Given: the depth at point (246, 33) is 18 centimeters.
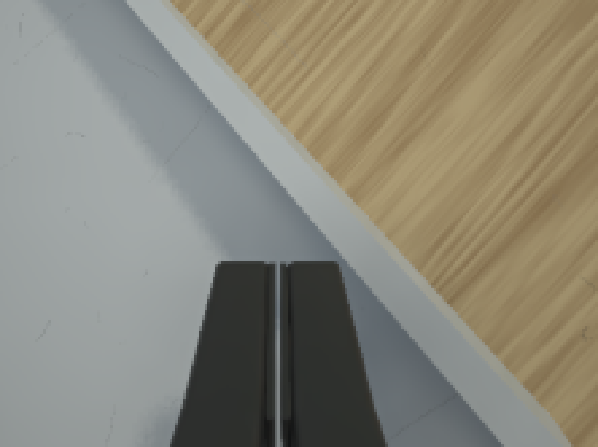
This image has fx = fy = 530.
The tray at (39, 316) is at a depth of 19 centimeters.
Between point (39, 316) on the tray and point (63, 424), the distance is 4 centimeters.
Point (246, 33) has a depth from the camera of 18 centimeters.
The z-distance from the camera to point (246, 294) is 10 centimeters.
